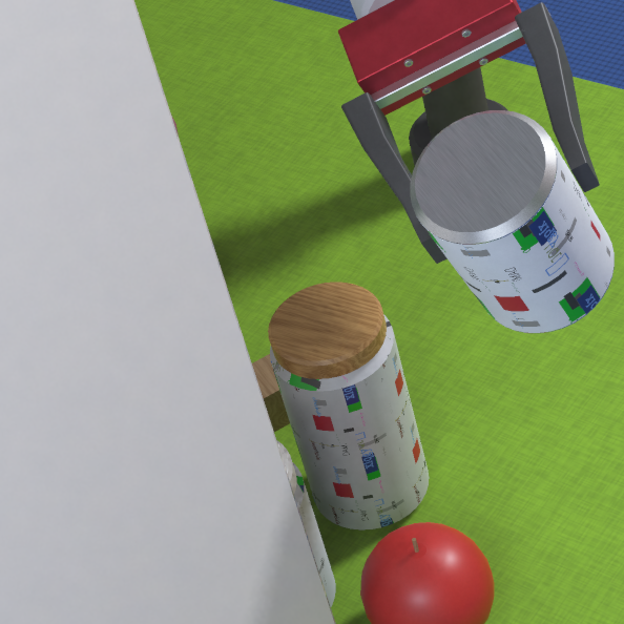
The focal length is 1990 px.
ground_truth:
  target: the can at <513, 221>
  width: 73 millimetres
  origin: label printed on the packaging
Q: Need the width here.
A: 73 millimetres
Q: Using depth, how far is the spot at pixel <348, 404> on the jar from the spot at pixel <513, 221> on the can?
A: 227 millimetres
